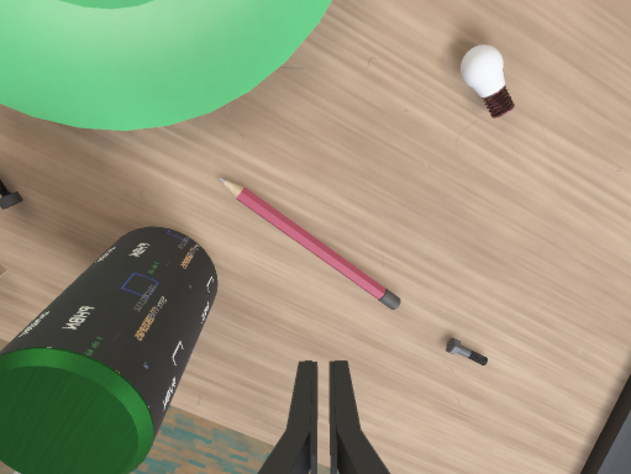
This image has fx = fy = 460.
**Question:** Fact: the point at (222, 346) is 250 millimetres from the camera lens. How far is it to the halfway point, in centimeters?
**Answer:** 12.5 cm.

